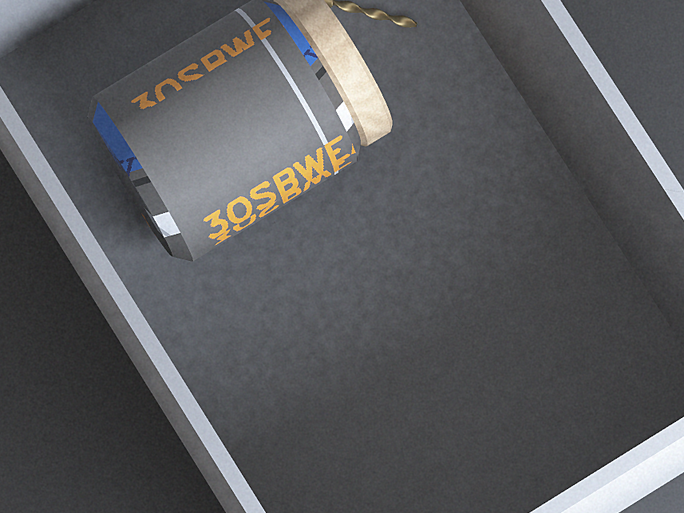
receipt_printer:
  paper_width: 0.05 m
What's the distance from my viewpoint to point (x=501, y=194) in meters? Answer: 1.69
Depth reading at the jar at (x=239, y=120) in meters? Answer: 1.62
